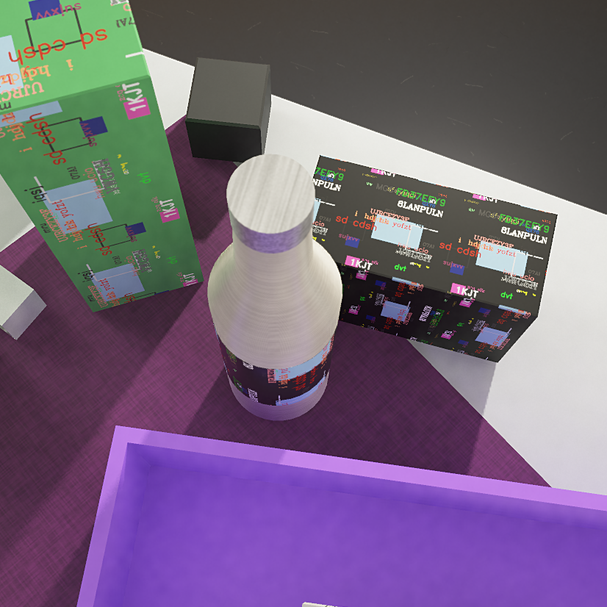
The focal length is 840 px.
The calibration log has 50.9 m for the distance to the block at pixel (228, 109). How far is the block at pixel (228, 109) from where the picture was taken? 50.9 m can't be right. It looks like about 50.9 centimetres.
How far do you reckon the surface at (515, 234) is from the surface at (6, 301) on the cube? 28.9 centimetres
